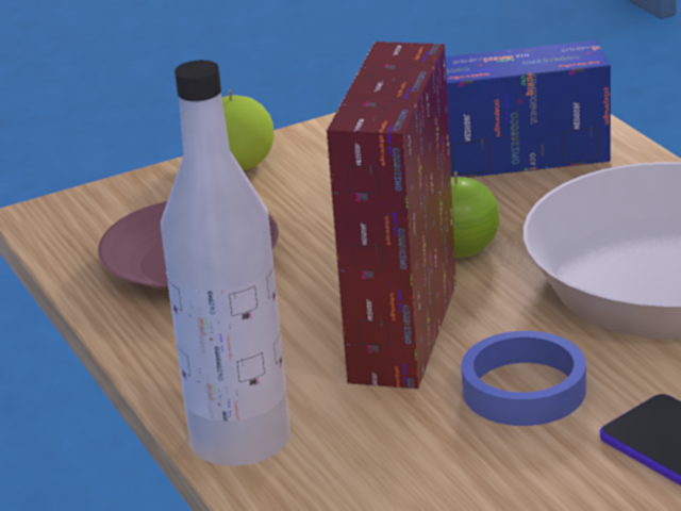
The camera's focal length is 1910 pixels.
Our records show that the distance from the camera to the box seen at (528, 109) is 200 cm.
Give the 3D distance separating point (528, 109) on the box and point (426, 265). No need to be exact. approximately 37 cm
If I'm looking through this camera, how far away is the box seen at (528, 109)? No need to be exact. 200 cm
